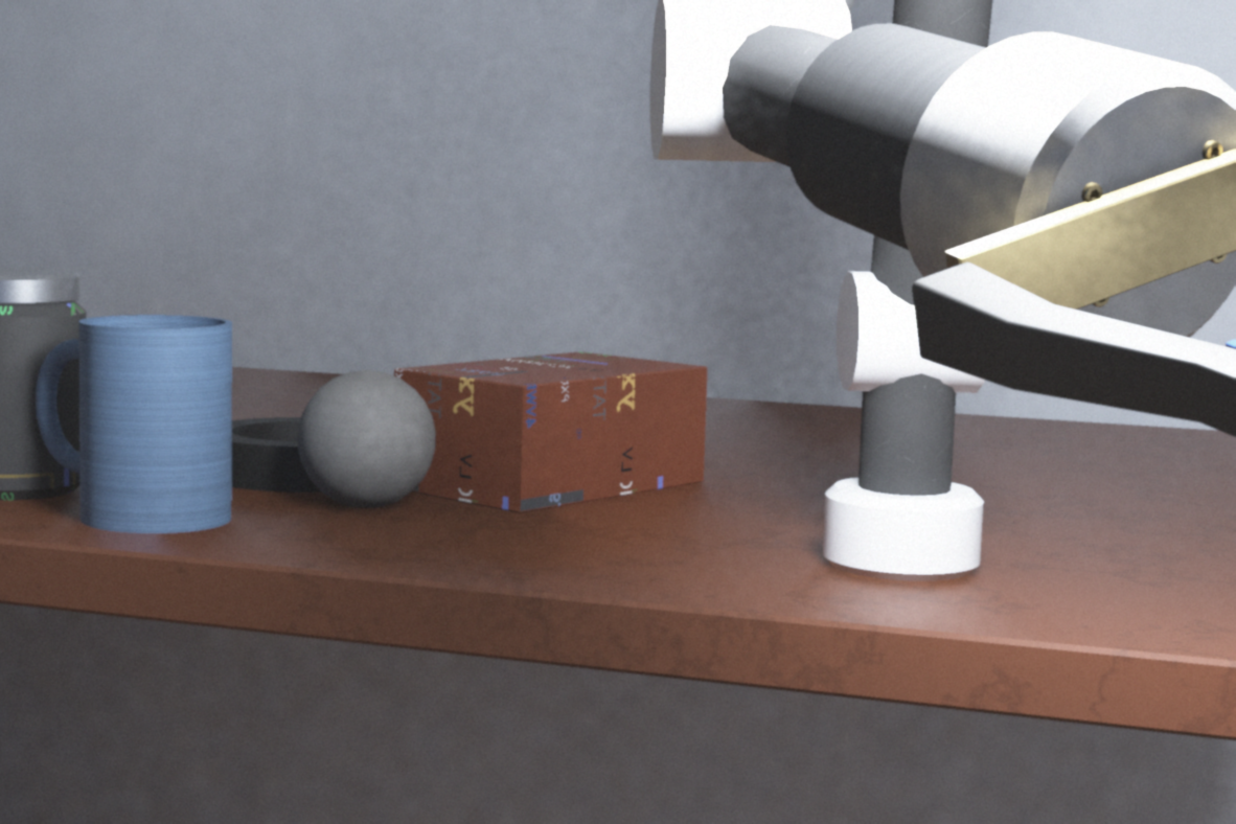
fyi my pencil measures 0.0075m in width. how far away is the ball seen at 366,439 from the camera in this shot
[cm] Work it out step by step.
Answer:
Real size ~ 6.6 cm
Opposite edges: (298, 439), (434, 439)
Size in the image = 434 - 298 = 136 px
Focal length ~ 2040 px
Depth = focal length * real size / size in the image = 2040 * 6.6 / 136 = 99.0 cm
